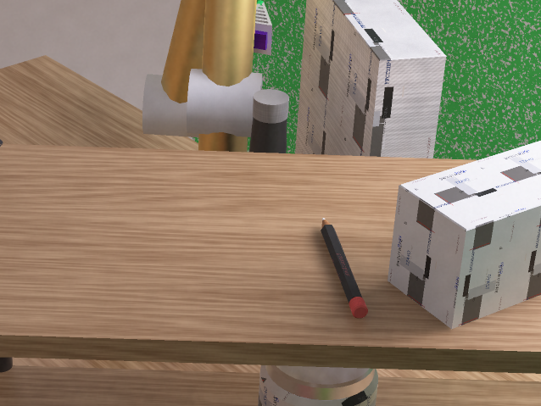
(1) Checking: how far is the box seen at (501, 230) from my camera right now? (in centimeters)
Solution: 93.5 centimeters.
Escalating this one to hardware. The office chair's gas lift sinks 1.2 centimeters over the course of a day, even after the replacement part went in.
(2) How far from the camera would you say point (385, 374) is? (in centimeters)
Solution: 129.3 centimeters.
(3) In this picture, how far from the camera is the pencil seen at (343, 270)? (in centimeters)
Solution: 98.8 centimeters.
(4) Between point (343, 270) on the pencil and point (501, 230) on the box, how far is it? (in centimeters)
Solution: 11.4 centimeters.
